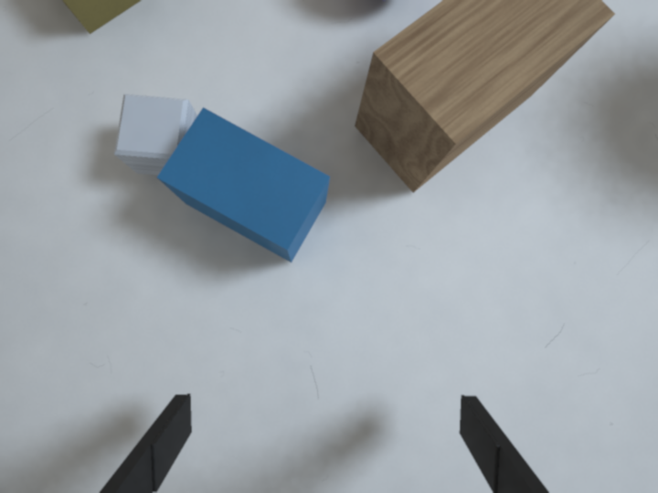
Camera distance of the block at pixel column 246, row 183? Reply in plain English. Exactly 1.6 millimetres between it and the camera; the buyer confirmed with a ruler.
That 1.6 millimetres doesn't fit this picture. I'd estimate 143 millimetres.

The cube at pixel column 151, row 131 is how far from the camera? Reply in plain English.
Close to 156 millimetres.

